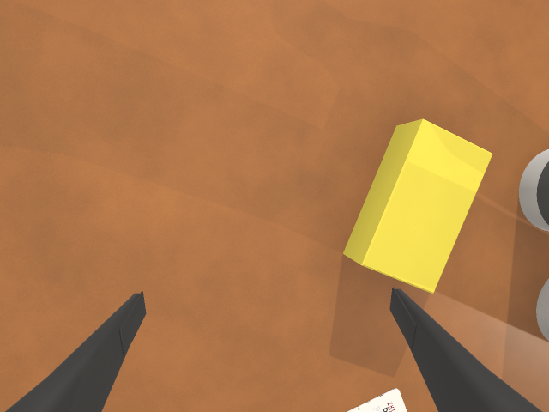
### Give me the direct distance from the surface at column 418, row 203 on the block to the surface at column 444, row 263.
4.1 centimetres

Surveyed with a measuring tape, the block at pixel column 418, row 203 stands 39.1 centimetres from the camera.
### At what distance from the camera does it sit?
39.1 centimetres

